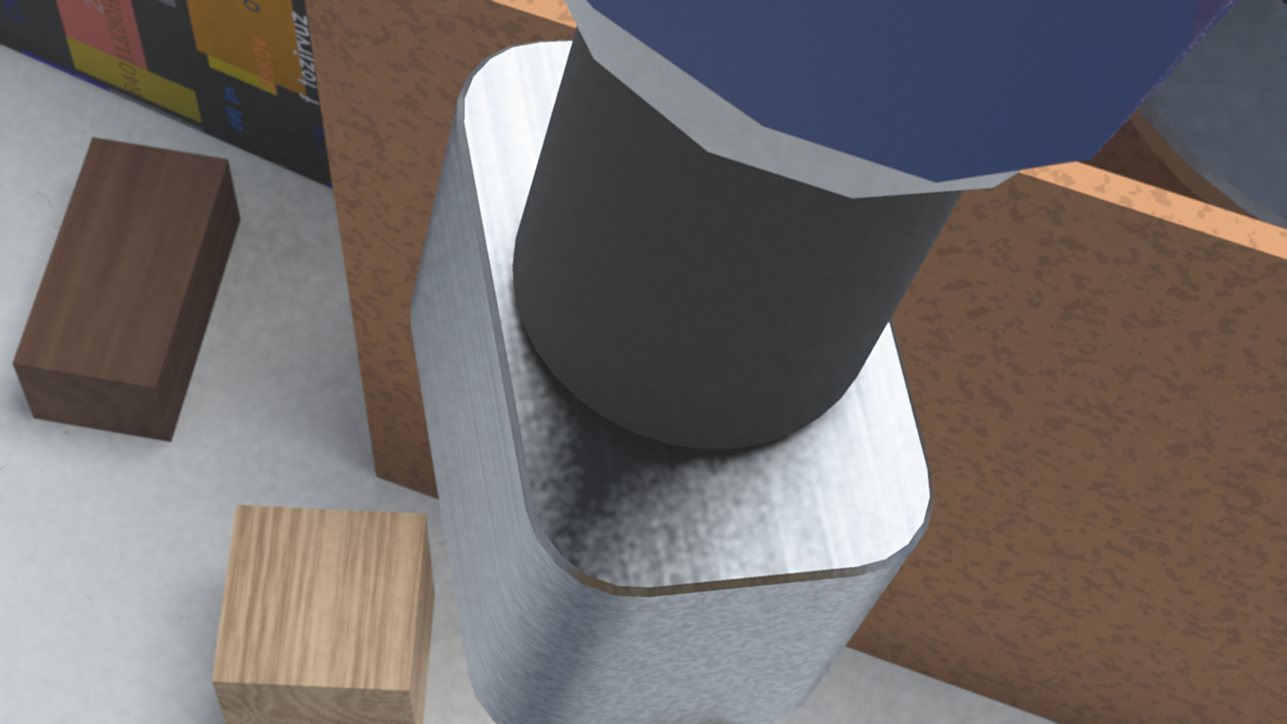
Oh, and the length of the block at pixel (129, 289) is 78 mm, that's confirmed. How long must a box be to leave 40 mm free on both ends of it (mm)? 158 mm.
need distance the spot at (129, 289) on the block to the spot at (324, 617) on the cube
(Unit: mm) 117 mm.
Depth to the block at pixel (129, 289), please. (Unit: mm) 656 mm.
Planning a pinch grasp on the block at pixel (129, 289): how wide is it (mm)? 46 mm.
